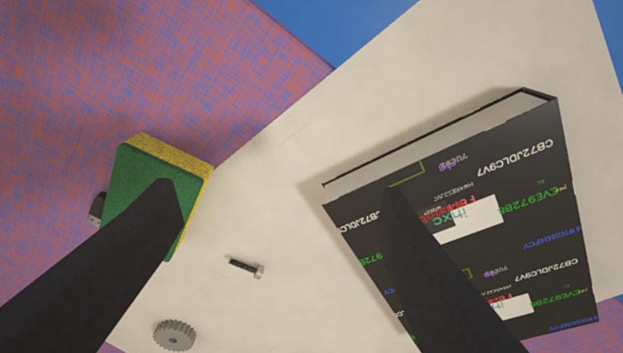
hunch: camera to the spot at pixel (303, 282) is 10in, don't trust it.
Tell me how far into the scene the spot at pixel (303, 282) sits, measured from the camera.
Estimated at 10.2in.

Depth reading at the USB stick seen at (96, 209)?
That's 8.5in.

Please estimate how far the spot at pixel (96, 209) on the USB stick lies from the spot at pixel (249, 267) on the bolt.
About 5.1in.

